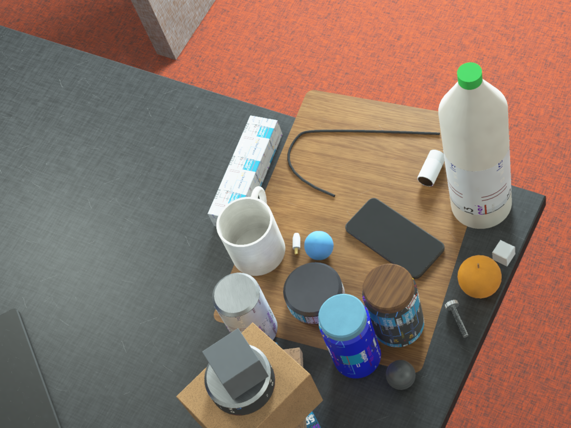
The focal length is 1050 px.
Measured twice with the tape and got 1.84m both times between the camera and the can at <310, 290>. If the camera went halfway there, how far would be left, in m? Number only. 0.92
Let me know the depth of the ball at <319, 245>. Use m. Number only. 1.88
